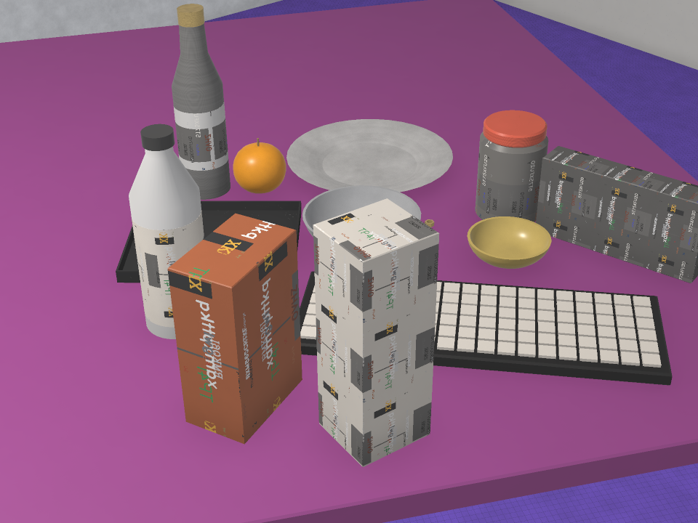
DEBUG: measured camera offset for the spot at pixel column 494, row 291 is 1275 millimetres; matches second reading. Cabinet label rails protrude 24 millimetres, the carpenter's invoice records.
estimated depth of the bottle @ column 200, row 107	1436 millimetres.
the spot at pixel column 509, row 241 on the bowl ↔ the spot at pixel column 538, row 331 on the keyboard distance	219 millimetres.
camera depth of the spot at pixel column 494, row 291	1275 millimetres.
